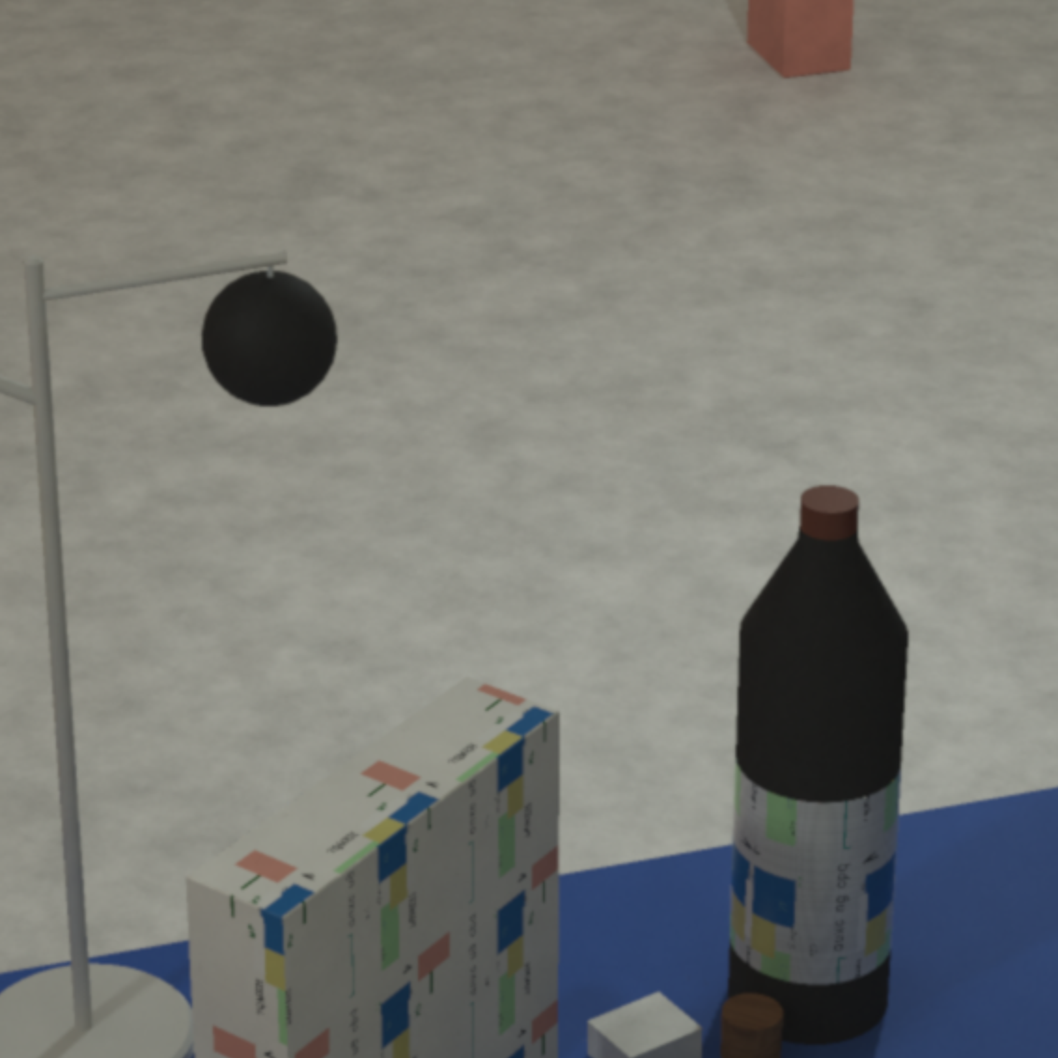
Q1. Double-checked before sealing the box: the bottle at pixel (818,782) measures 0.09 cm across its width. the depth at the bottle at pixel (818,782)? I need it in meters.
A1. Estimated at 1.88 metres.

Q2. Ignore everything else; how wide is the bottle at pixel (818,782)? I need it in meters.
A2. About 0.09 metres, going by the photo. Is 0.09 cm a typo?

